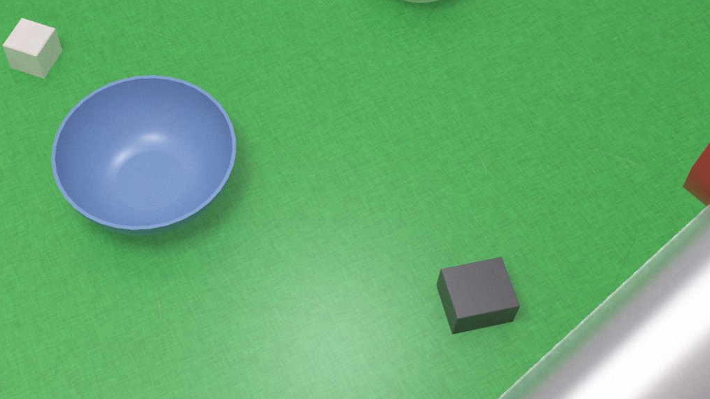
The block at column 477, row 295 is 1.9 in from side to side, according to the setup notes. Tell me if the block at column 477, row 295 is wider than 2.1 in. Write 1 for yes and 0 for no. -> 0
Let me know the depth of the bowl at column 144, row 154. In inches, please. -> 29.9
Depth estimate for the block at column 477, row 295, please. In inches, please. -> 26.4
